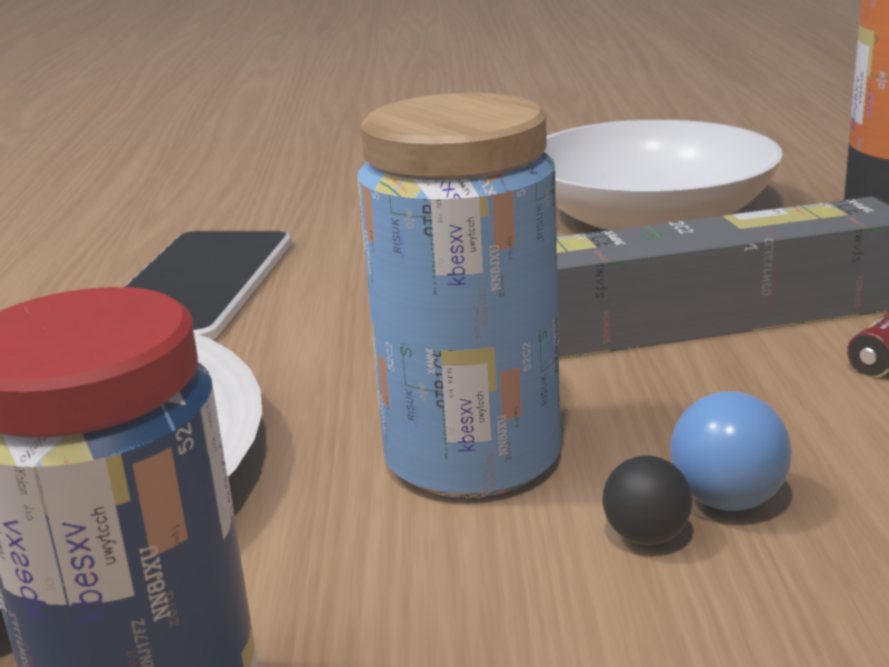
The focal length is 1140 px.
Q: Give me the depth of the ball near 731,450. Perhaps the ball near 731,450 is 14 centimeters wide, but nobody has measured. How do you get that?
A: True size ≈ 3.9 cm
Edges: (687, 478), (781, 420)
Apparent size = sqrt((781 - 687)^2 + (478 - 420)^2) = 110 px
Depth = focal length * true size / apparent size = 1140 * 3.9 / 110 = 40.4 cm
